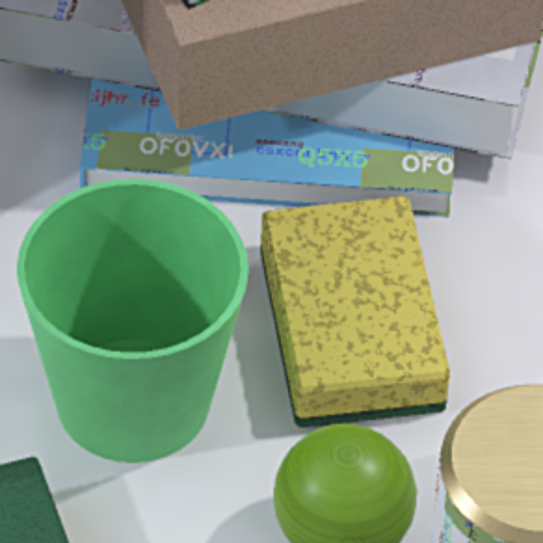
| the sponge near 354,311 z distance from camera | 1.39 m |
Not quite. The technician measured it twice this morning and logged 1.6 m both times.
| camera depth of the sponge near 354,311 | 1.6 m |
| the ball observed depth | 1.5 m |
